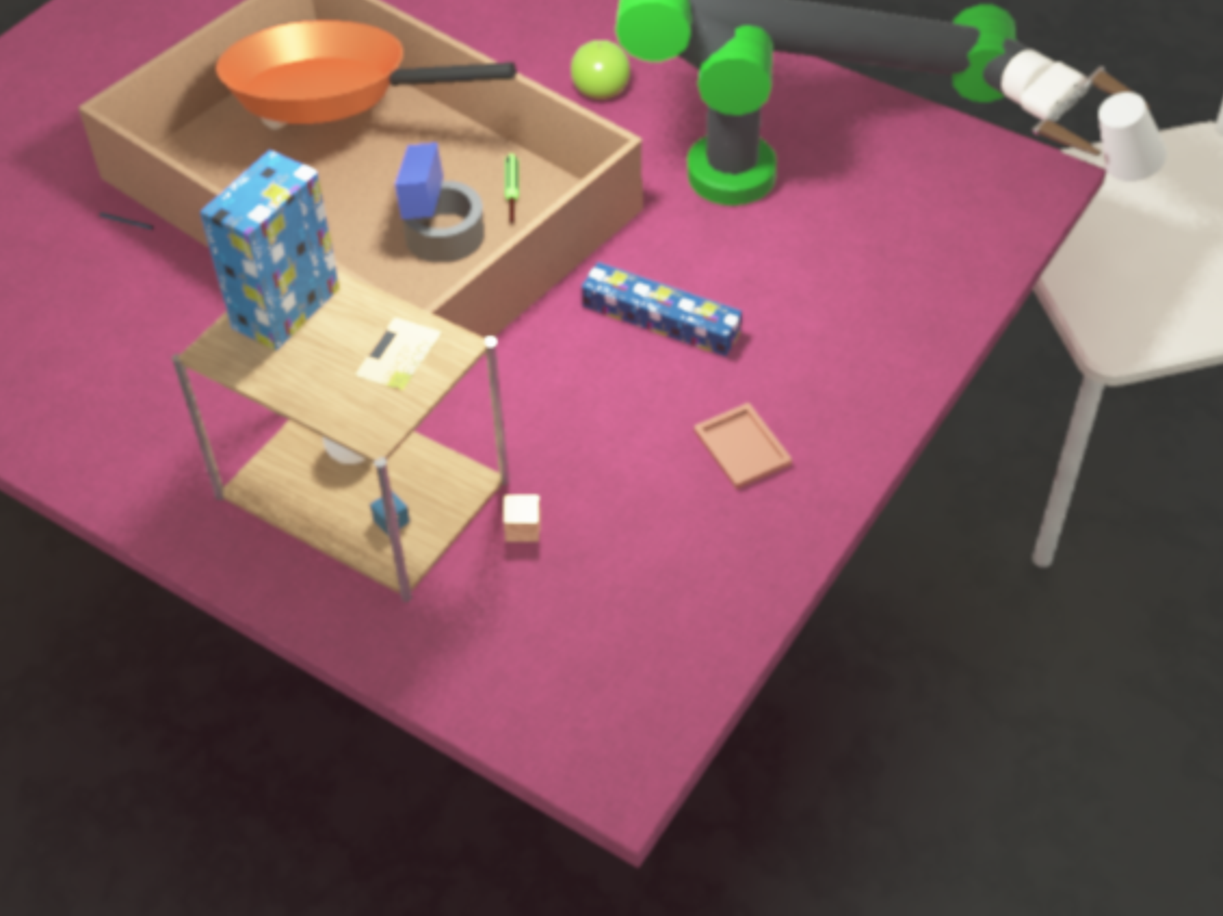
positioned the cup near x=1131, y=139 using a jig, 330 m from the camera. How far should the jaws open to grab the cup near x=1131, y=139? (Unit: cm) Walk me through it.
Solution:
330 m can't be right, so I'll go by the picture.
Distance from the camera ≈ 215.4 cm
Opposite edges: (1102, 140), (1158, 134)
Size in the image = sqrt((1158 - 1102)^2 + (140 - 134)^2) = 56 px
Focal length ≈ 1730 px
Physical size = distance from the camera * size in the image / focal length = 215.4 * 56 / 1730 = 7.0 cm
